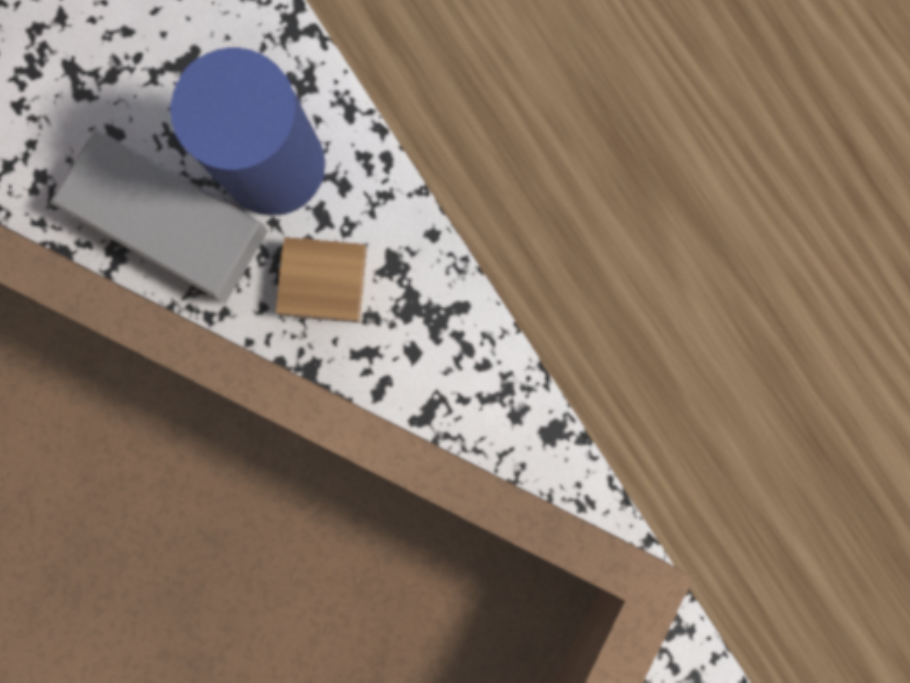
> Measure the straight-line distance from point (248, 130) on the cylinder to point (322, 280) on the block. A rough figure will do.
approximately 8 centimeters
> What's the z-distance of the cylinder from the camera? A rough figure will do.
approximately 41 centimeters
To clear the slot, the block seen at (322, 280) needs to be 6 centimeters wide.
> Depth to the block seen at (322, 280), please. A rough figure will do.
approximately 48 centimeters
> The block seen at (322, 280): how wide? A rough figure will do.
approximately 2 centimeters
